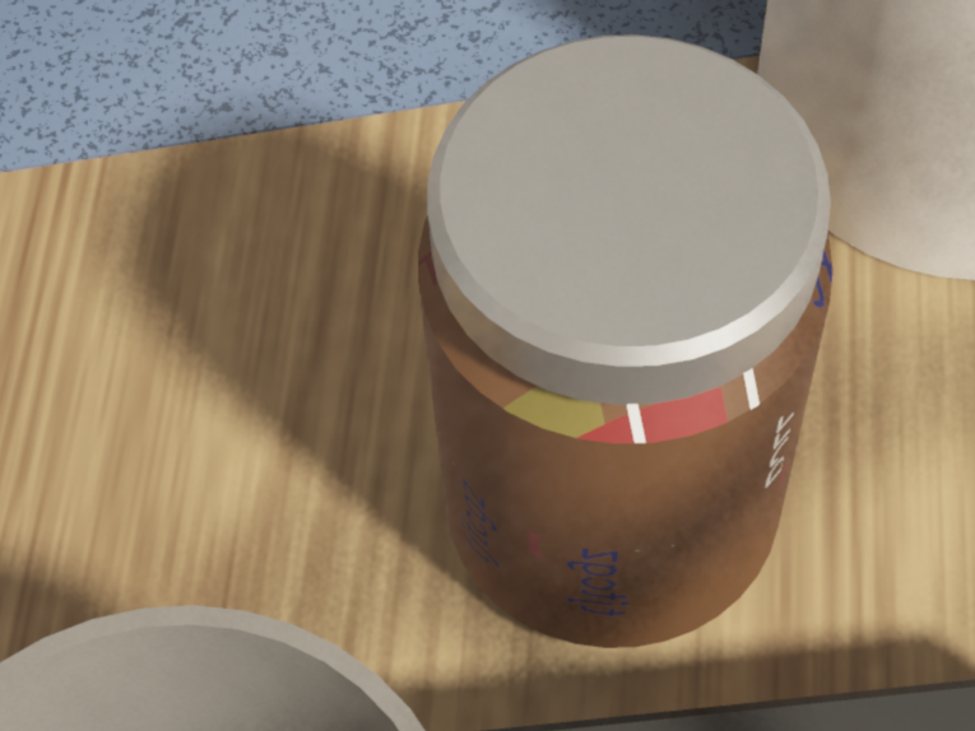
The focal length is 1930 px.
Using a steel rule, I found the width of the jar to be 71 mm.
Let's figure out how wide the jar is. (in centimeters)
7.1
